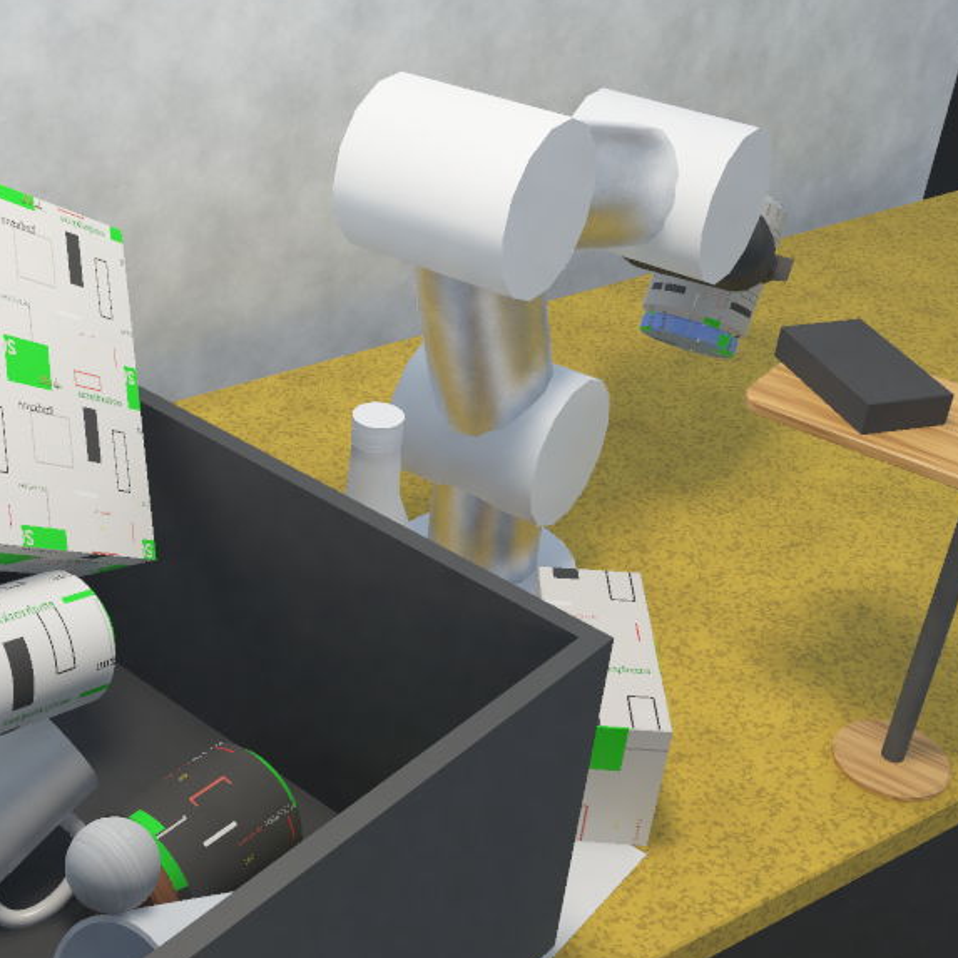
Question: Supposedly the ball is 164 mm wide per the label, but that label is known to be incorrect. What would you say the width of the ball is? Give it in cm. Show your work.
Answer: Distance from the camera ≈ 70.2 cm
Edges: (66, 865), (159, 865)
Size in pixels = 159 − 66 = 93 px
Focal length ≈ 1590 px
Real size = distance from the camera × size in pixels / focal length = 70.2 × 93 / 1590 = 4.1 cm
